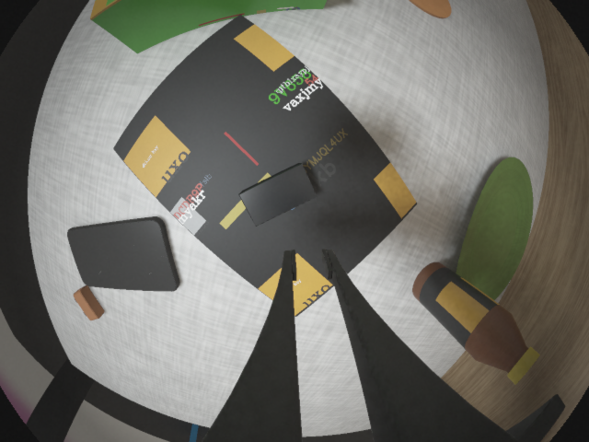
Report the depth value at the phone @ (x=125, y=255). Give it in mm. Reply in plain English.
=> It's 150mm away.
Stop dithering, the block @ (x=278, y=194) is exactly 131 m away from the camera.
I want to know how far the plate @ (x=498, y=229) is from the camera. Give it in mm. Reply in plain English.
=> The camera is 204mm from the plate @ (x=498, y=229).
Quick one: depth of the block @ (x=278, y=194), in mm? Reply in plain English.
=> I think there's been a mix-up: it looks like 131mm, not 131 m.
